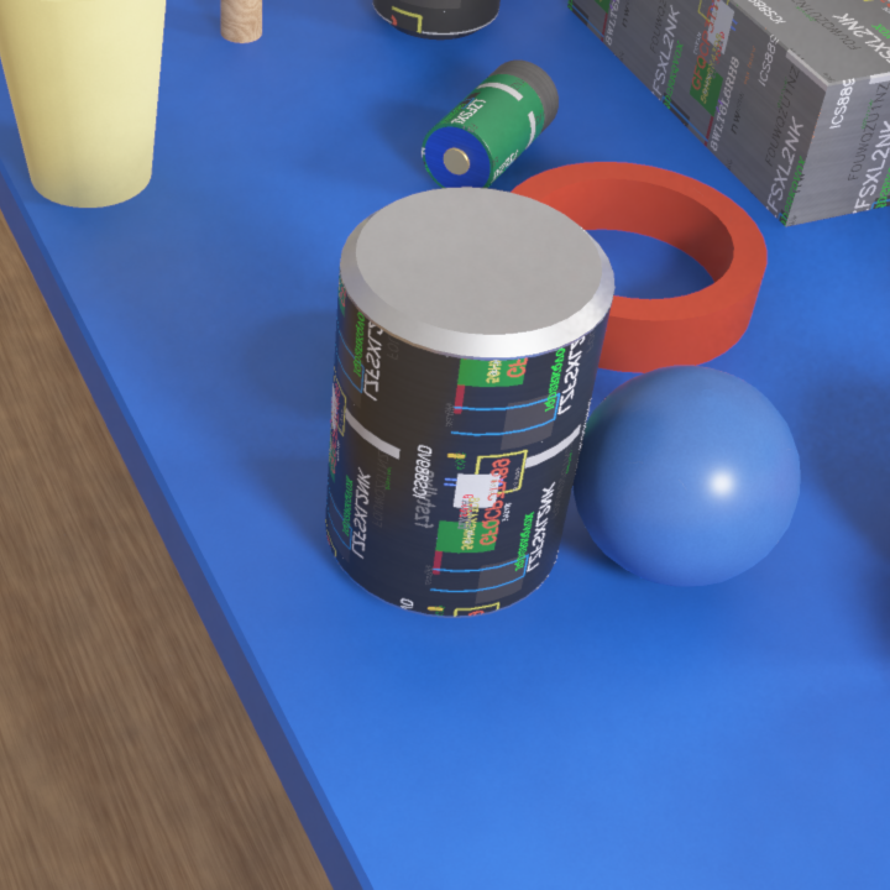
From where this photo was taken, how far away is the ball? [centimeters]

42.3 cm

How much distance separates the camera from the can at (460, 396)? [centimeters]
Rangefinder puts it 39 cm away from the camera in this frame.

39 cm

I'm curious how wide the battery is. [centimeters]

3.1 cm

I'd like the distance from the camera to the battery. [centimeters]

60.1 cm

